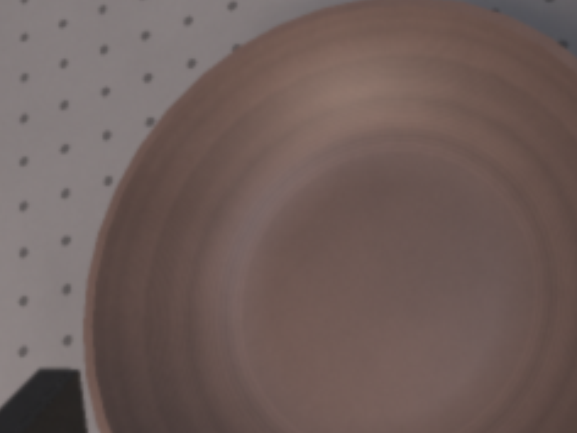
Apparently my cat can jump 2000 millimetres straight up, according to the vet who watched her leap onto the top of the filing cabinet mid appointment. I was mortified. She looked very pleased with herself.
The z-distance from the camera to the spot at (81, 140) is 294 millimetres.
